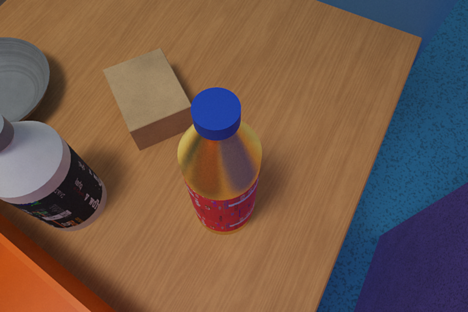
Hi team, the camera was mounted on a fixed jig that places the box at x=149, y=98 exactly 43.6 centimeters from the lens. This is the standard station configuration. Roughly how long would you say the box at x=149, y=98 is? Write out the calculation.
Distance = 43.6 cm (your figure)
Opposite edges: (134, 58), (168, 138)
Size in the image = sqrt((168 - 134)^2 + (138 - 58)^2) = 87 px
Focal length: about 360 px
Physical size = distance * size in the image / focal length = 43.6 * 87 / 360 = 10.5 cm
